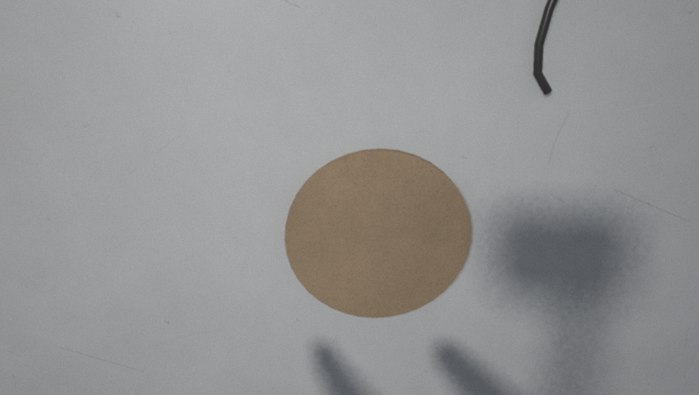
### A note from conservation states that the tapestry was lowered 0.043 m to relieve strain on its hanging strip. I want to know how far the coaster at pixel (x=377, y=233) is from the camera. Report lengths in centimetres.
approx. 21.5 cm

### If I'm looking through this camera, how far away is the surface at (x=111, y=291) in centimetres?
approx. 23.1 cm

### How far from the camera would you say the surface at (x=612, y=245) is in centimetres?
approx. 22.3 cm

